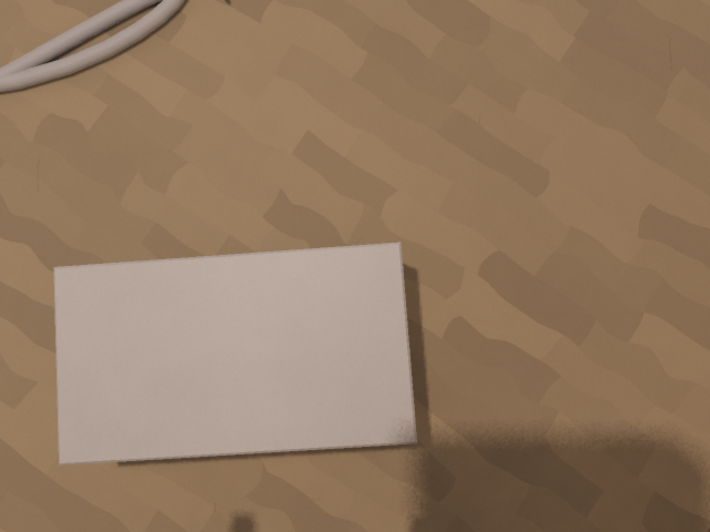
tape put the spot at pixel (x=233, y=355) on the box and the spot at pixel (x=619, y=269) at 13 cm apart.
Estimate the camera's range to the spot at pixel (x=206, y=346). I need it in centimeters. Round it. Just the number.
17
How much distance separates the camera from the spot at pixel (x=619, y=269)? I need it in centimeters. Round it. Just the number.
21
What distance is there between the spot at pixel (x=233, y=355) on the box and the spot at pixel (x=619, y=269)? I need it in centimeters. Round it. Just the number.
13
